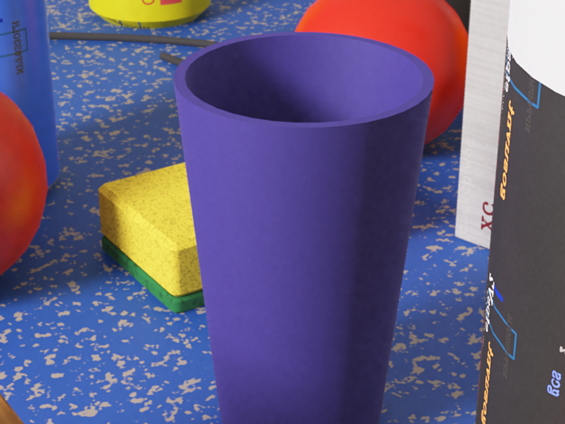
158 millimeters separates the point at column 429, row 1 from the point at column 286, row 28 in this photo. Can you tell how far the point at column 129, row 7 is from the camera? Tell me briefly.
624 millimeters from the camera.
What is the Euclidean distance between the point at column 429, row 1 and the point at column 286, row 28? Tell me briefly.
158 millimeters
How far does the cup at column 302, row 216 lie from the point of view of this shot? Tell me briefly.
That's 304 millimeters.
